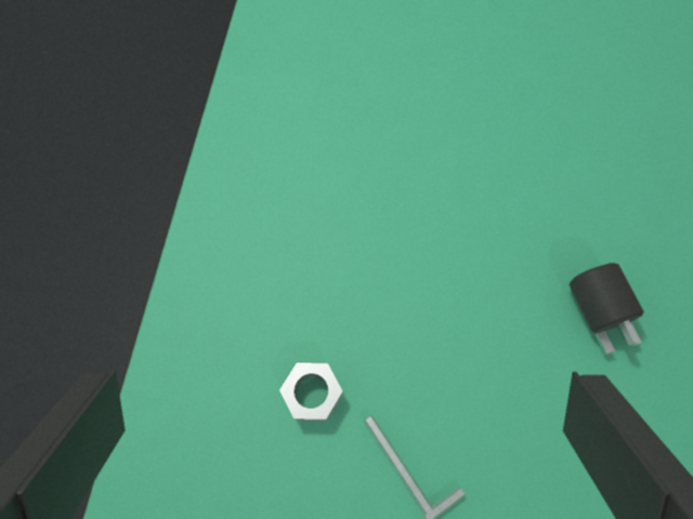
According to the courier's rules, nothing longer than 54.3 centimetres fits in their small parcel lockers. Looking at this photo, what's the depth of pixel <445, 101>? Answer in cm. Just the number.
49.7
